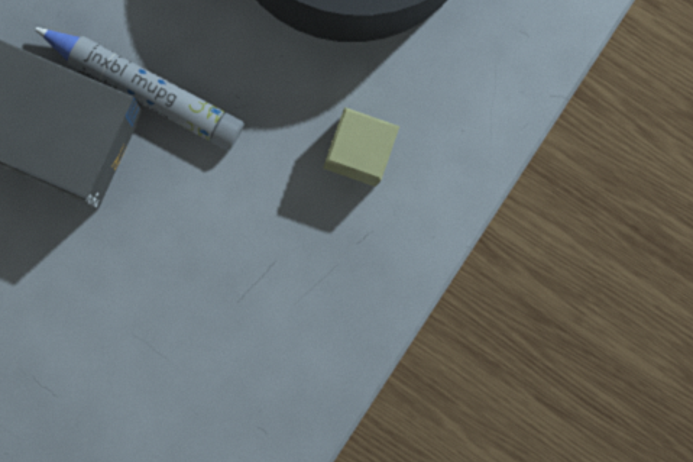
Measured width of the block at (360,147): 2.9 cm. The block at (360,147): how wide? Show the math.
Real size ≈ 2.9 cm (from the question)
So the width is 2.9 cm.
